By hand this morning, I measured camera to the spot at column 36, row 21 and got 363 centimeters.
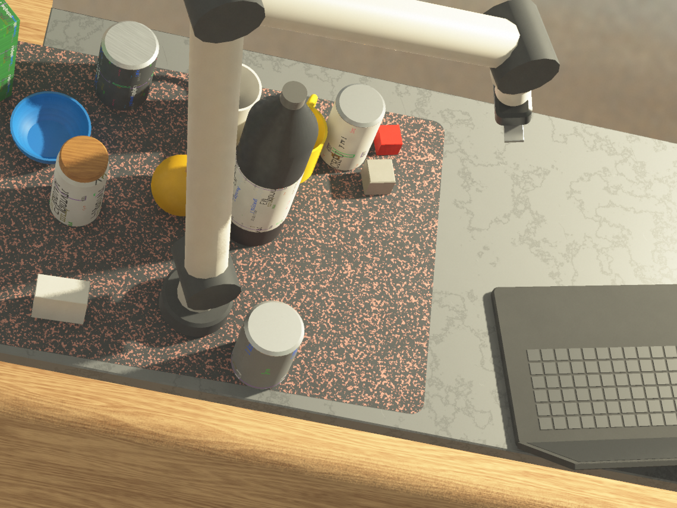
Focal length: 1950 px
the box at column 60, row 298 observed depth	237 centimeters.
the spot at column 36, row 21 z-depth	363 centimeters.
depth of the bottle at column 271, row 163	233 centimeters.
